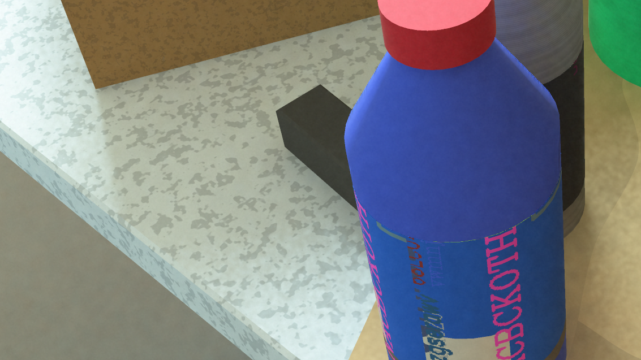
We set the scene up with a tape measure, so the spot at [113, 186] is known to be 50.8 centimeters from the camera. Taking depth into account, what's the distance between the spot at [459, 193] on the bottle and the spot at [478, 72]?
The distance from the spot at [459, 193] on the bottle to the spot at [478, 72] is 3.3 centimeters.
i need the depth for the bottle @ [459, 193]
The camera sees the bottle @ [459, 193] at a depth of 32.1 centimeters.
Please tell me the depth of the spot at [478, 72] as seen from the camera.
The spot at [478, 72] has a depth from the camera of 31.4 centimeters.
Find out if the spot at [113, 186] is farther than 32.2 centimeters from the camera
Yes.
